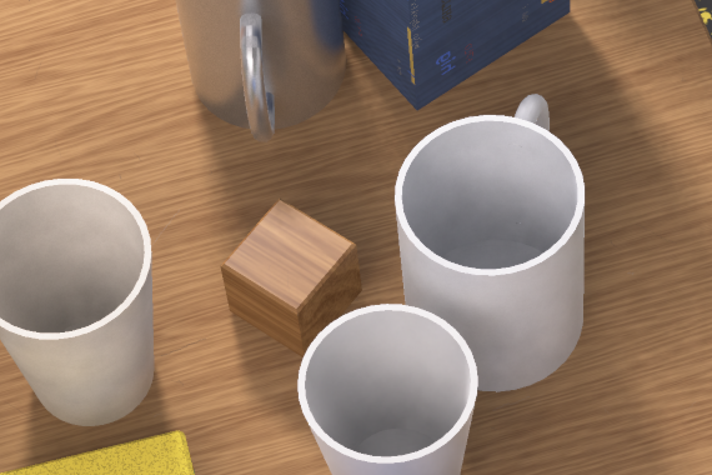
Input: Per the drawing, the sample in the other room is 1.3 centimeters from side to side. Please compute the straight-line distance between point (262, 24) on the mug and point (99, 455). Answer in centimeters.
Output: Approx. 21.5 centimeters.
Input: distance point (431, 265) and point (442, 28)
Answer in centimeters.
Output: Approx. 16.4 centimeters.
